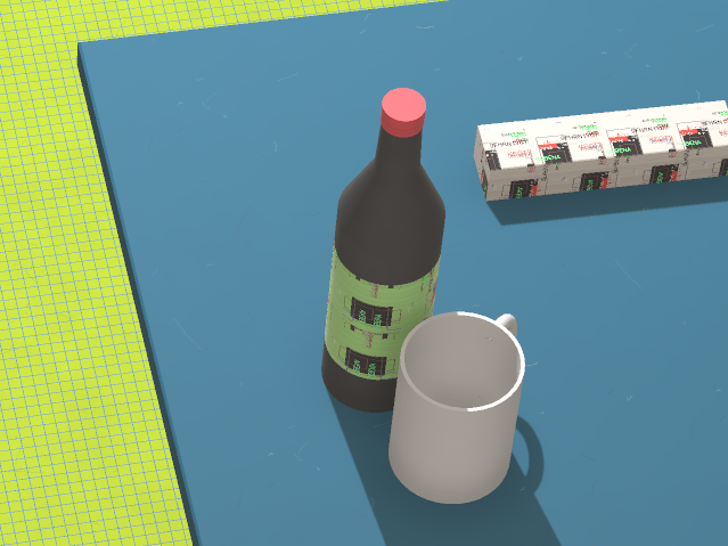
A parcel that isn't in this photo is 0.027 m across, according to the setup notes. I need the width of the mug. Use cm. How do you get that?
Depth ≈ 296.7 cm
Edges: (396, 398), (516, 413)
Size in pixels = √((516 − 396)² + (413 − 398)²) = 121 px
Focal length ≈ 4190 px
True size = depth × size in pixels ÷ focal length = 296.7 × 121 ÷ 4190 = 8.6 cm
